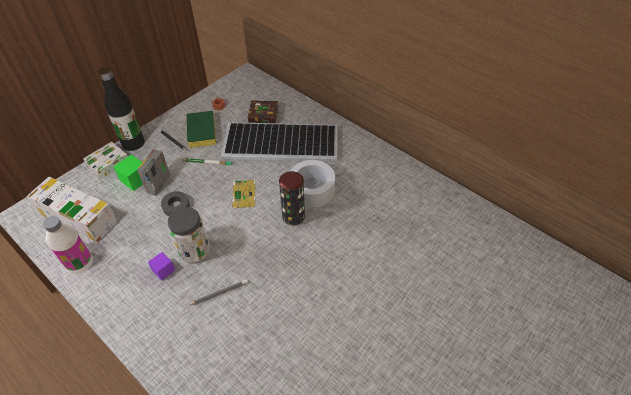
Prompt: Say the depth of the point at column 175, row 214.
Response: 101.2 cm

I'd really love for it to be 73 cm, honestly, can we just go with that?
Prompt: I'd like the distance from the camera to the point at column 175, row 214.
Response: 101.2 cm

